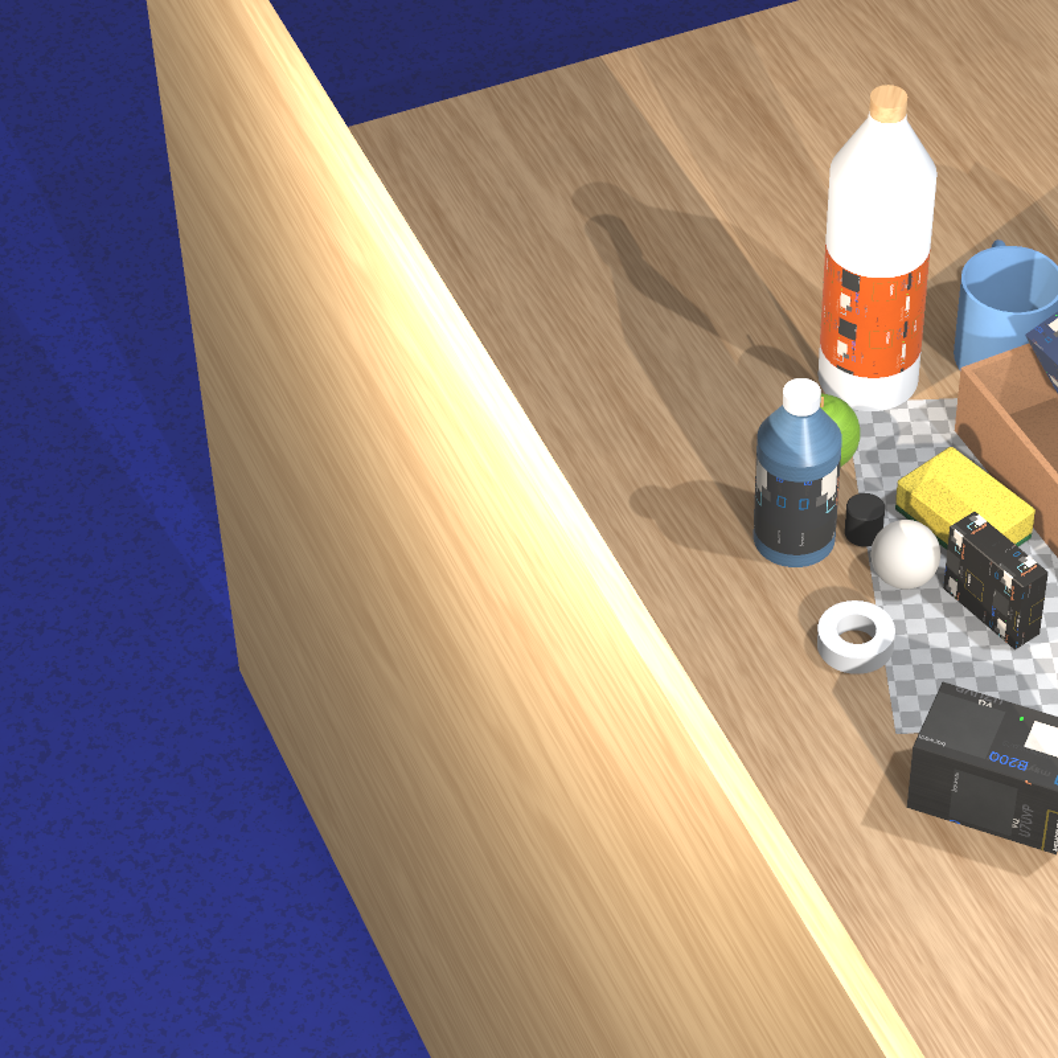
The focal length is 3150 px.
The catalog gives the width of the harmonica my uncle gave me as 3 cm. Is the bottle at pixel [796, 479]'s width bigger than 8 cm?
nope

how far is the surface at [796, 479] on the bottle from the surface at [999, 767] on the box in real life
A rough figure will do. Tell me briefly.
Looks like 31 cm.

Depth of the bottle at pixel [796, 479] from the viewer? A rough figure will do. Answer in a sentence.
That's 253 cm.

